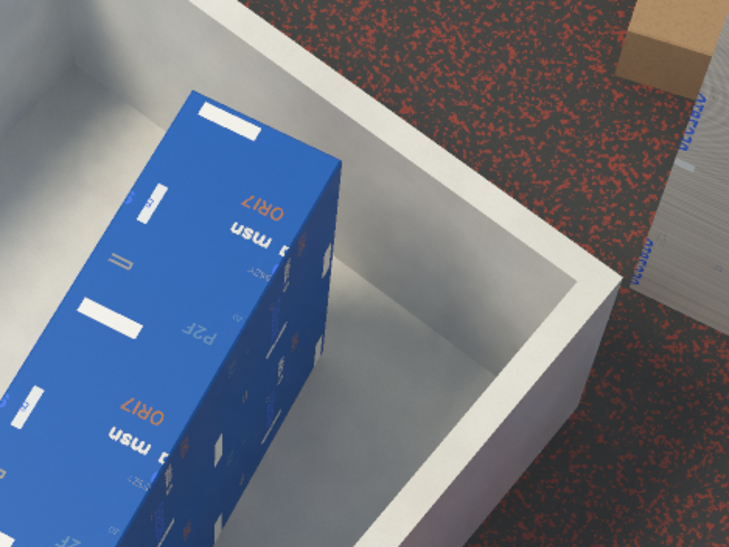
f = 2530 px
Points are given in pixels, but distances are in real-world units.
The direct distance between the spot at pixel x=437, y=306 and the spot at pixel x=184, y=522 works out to 0.16 metres.
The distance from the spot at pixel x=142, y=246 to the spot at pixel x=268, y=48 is 0.12 metres.
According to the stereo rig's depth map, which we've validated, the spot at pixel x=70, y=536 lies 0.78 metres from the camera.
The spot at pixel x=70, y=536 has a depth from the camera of 0.78 metres.
